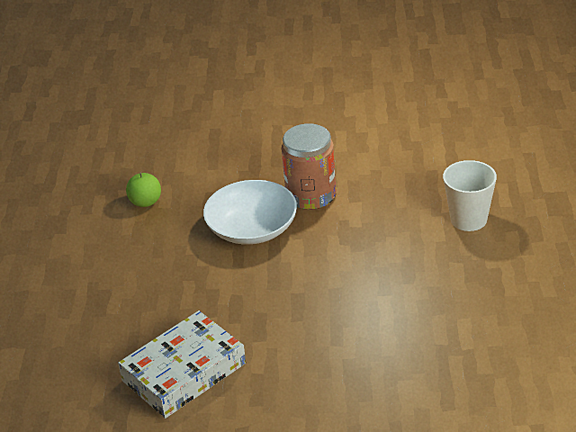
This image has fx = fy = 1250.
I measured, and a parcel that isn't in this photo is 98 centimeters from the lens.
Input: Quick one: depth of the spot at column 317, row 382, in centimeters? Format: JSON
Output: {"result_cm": 185}
